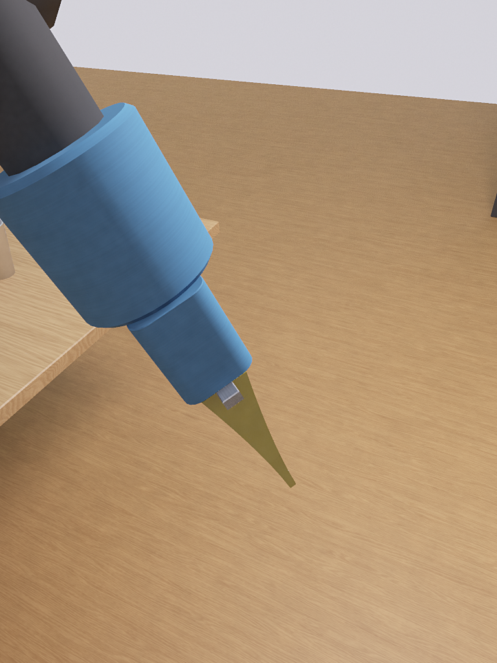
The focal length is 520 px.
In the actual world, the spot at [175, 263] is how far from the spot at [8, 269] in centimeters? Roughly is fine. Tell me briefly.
Close to 92 cm.

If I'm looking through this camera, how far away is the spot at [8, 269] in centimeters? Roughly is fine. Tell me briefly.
It's roughly 103 cm from the lens.

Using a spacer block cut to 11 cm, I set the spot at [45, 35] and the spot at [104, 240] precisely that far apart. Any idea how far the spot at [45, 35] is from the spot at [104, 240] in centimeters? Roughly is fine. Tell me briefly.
11 cm

